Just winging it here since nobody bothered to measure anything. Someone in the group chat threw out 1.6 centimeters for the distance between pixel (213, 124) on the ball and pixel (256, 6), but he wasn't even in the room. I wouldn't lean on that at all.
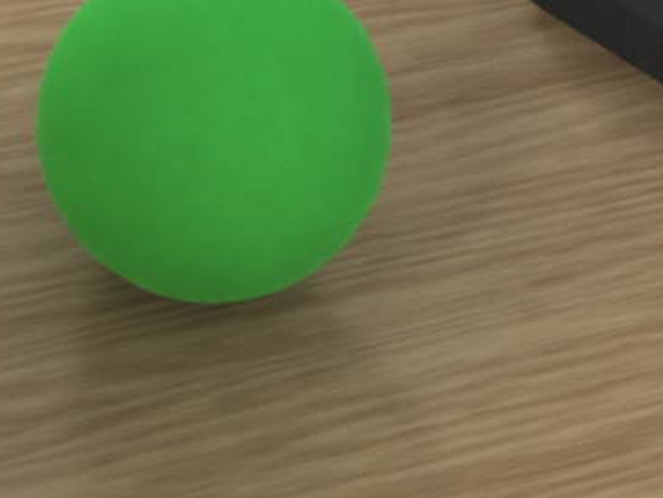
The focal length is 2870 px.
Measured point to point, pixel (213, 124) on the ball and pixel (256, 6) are 1.9 centimeters apart.
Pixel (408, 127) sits 47.3 centimeters from the camera.
